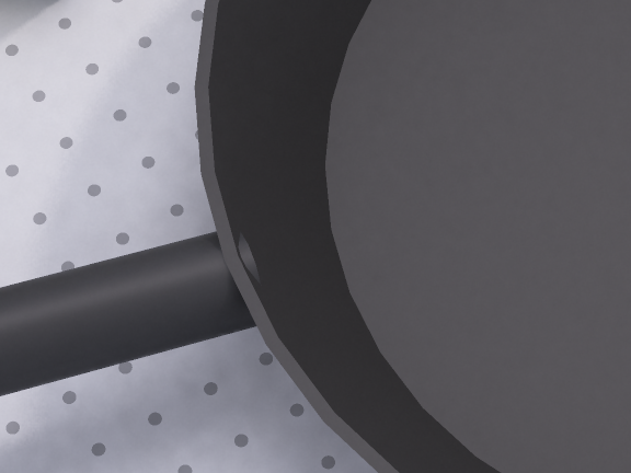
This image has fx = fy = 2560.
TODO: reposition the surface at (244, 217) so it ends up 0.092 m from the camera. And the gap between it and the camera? 0.551 m
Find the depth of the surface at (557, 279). 0.58 m
